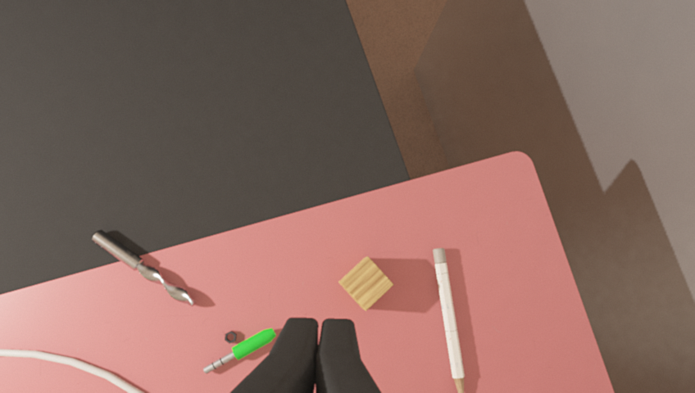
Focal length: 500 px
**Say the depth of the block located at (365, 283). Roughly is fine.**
44 cm

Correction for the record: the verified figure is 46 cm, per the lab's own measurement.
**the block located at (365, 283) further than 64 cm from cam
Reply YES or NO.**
NO

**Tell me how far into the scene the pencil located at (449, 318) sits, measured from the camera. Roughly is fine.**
48 cm

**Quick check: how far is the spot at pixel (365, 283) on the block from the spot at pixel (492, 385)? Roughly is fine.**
16 cm

